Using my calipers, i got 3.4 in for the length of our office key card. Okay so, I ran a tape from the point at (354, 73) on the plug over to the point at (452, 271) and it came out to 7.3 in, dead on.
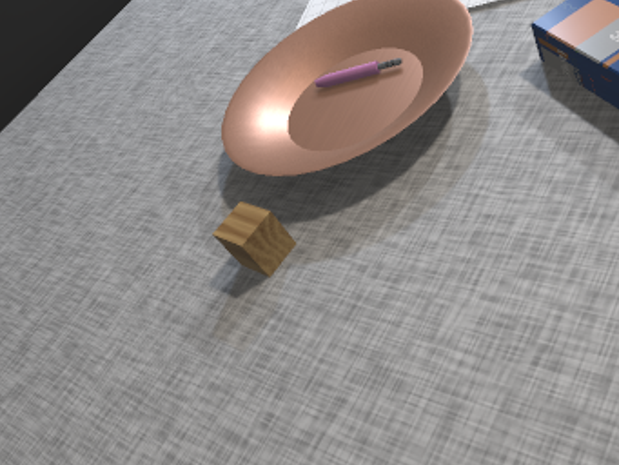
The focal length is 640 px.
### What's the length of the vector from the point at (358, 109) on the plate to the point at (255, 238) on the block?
4.8 in

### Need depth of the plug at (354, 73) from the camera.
17.2 in

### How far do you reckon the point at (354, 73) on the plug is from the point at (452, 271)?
7.3 in

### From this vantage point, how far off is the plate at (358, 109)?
16.5 in

